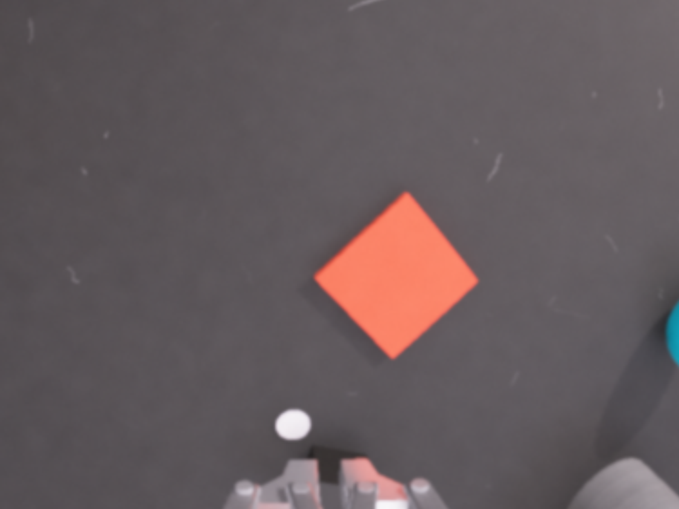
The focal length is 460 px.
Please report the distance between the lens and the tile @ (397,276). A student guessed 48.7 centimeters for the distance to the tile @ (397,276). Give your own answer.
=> 22.8 centimeters
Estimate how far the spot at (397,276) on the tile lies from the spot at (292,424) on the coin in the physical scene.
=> 9.9 centimeters
